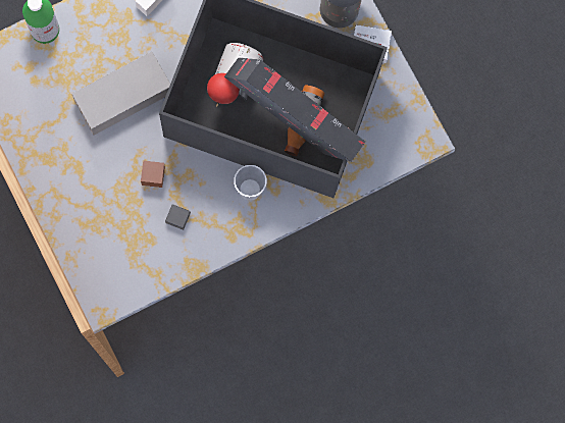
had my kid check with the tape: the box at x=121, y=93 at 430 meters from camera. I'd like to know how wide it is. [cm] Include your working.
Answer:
430 meters can't be right, so I'll go by the picture.
Distance: about 368.2 cm
Endpoints: (111, 72), (133, 113)
Size in the image = sqrt((133 - 111)^2 + (113 - 72)^2) = 47 px
Focal length: about 1680 px
True size = distance * size in the image / focal length = 368.2 * 47 / 1680 = 10.3 cm
